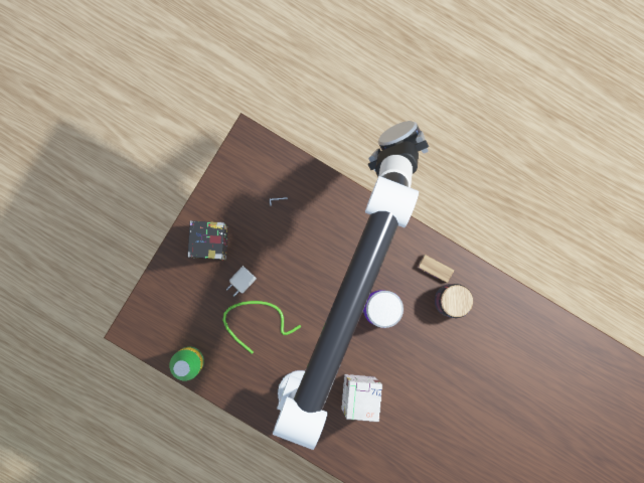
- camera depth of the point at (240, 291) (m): 2.85
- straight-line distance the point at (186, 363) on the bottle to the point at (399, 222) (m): 0.5
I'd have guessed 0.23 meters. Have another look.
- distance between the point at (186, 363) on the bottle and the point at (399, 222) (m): 0.5
